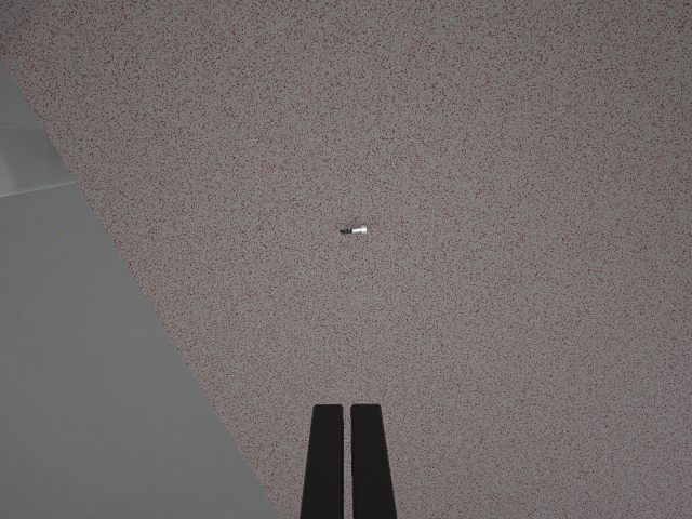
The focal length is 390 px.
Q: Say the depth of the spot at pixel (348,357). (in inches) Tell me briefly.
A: Looks like 18.3 inches.
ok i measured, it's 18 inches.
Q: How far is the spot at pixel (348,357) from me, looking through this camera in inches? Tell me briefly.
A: 18 inches from the camera.
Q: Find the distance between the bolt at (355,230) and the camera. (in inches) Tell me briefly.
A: The camera is 15.8 inches from the bolt at (355,230).
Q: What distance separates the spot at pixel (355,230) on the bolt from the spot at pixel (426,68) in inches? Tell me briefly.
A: Straight line: 6.5 inches.
